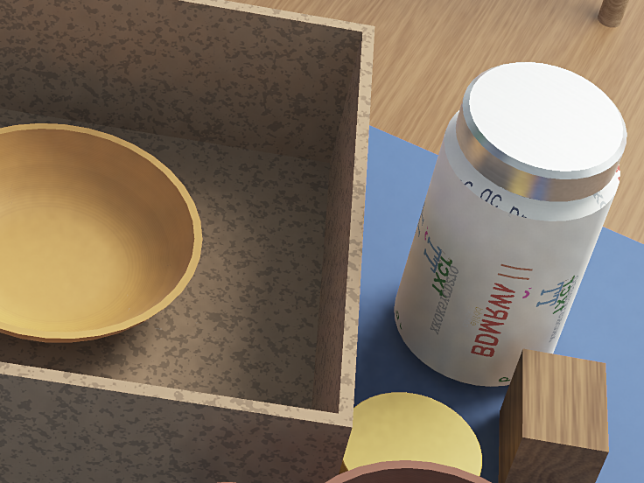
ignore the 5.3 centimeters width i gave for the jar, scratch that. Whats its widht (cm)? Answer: 6.3
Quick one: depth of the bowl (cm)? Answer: 76.6
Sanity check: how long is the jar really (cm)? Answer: 12.5
